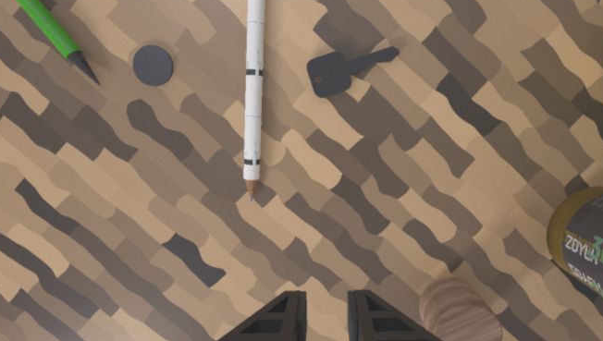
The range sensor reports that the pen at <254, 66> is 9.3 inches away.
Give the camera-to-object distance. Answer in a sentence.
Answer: The stated value is 9.3 inches.
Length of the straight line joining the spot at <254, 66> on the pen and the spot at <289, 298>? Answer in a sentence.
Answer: I get 6.4 inches.
